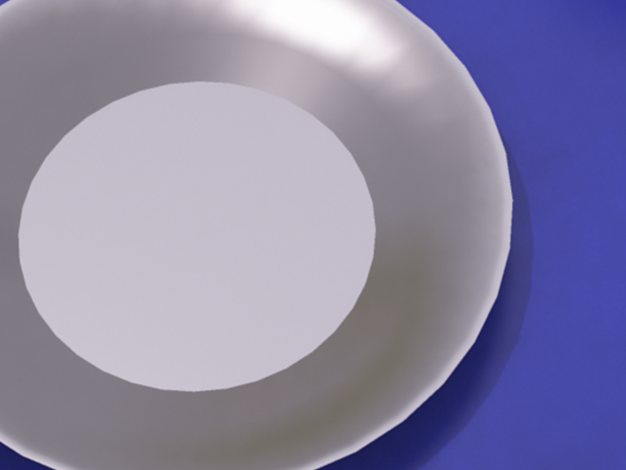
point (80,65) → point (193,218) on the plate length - 0.067 metres
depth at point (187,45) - 1.009 metres
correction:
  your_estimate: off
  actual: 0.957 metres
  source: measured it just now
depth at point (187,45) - 0.957 metres
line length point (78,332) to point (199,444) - 0.057 metres
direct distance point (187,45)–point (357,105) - 0.057 metres
